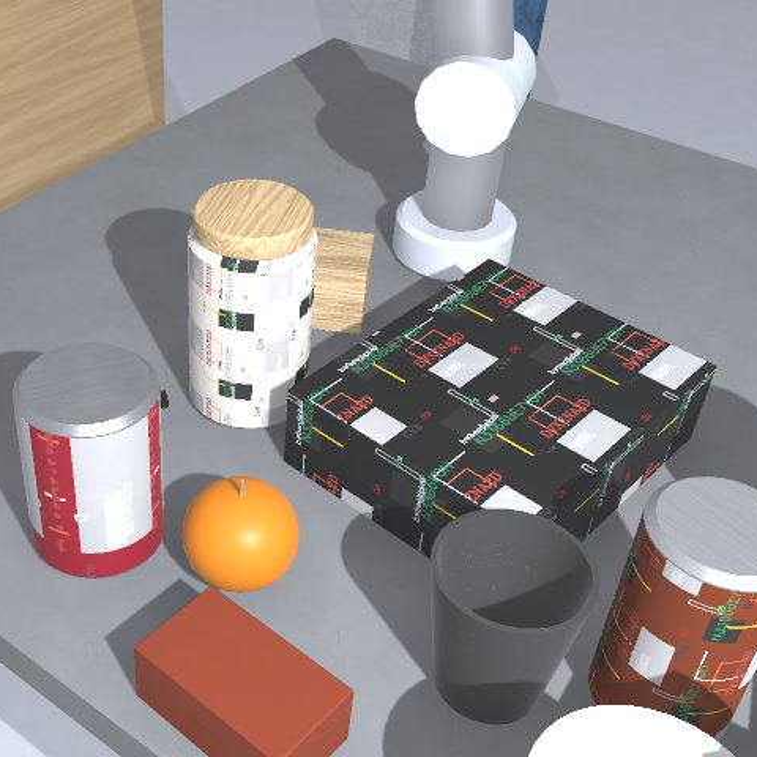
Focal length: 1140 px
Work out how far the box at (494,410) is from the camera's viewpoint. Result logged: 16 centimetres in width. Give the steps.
Actual size = 16.0 cm (given)
Endpoints: (342, 353), (634, 491)
Size in the image = √((634 − 342)² + (491 − 353)²) = 323 px
Depth = focal length × actual size ÷ size in the image = 1140 × 16.0 ÷ 323 = 56.5 cm
